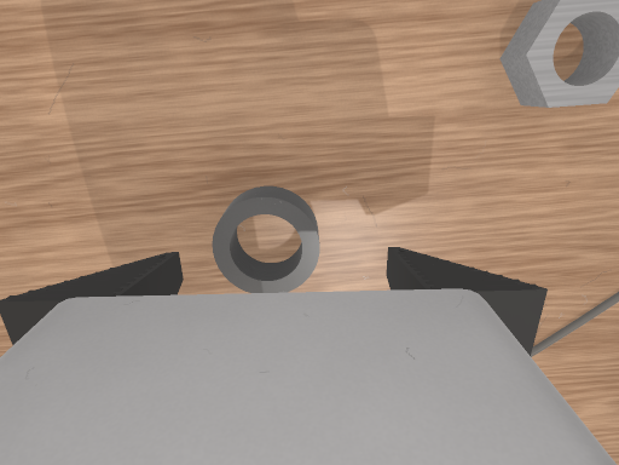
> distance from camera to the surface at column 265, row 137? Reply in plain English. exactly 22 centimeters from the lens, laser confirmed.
Seen from the camera, the surface at column 265, row 137 lies at a depth of 22 centimeters.
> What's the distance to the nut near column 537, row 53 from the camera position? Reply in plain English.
The distance from the camera to the nut near column 537, row 53 is 18.1 centimeters.
